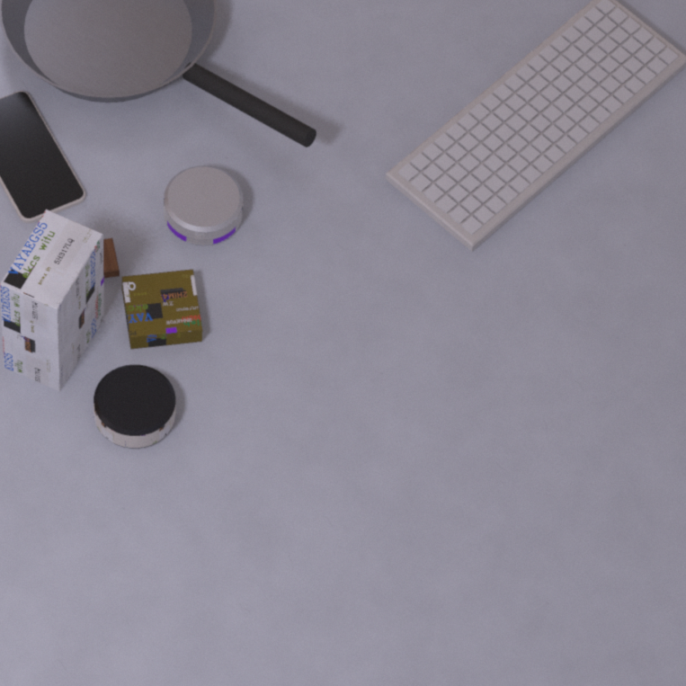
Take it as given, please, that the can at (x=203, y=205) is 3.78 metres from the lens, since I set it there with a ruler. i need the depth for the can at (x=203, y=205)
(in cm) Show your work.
Distance from the camera = 378.0 cm (as stated)
Answer: 378.0 cm
